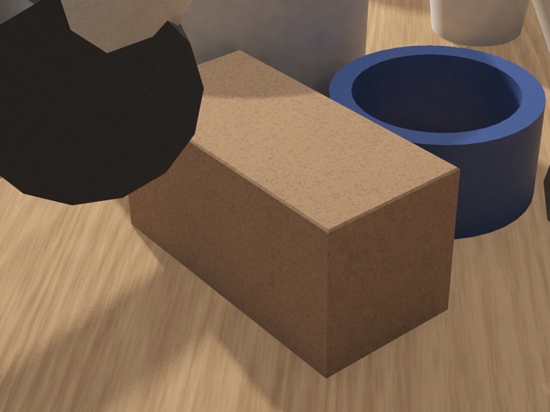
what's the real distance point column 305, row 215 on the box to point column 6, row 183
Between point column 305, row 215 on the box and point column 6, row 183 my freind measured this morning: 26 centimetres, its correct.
The stated value is 26 centimetres.
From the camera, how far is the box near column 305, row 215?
That's 49.9 centimetres.
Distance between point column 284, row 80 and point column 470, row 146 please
Straight line: 10.5 centimetres.
